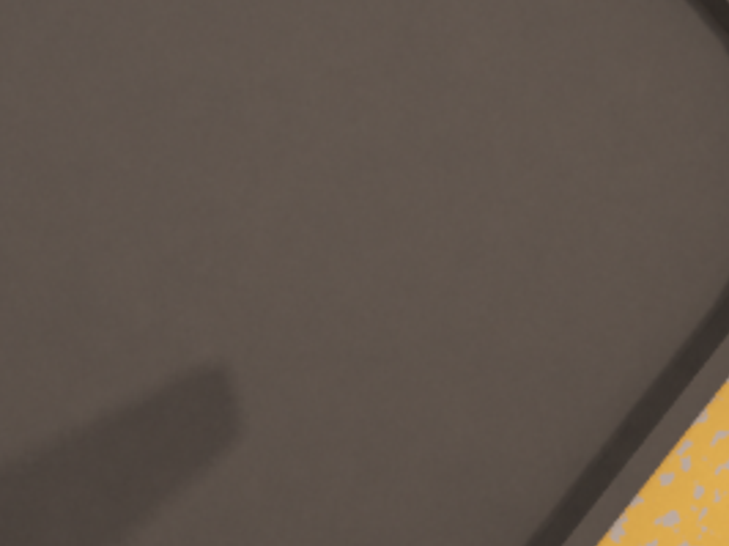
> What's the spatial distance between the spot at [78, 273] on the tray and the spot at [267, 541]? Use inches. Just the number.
2.5
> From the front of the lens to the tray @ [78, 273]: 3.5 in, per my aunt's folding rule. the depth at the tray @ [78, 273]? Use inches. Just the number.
3.5
